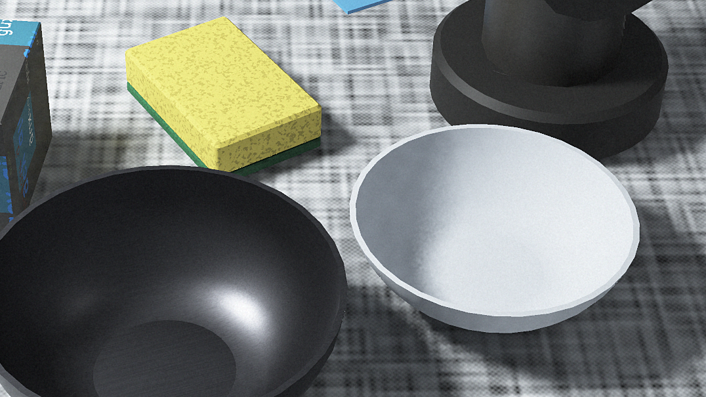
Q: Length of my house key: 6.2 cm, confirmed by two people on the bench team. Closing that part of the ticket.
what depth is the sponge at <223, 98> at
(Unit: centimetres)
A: 85.6
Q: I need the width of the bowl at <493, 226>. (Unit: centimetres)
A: 13.8
